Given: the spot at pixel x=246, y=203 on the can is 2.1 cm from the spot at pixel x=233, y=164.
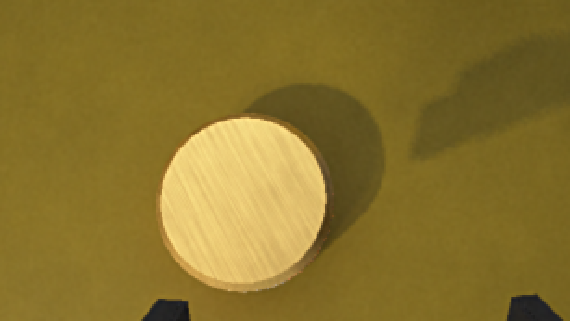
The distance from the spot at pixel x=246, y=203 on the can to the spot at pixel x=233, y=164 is 2.1 cm.
